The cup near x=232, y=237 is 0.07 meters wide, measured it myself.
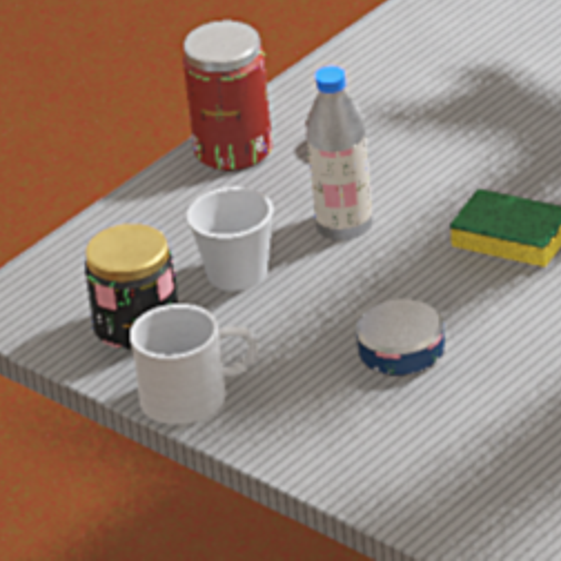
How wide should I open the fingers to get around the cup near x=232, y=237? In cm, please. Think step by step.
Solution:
True size = 7.0 cm, as given
So the width is 7.0 cm.
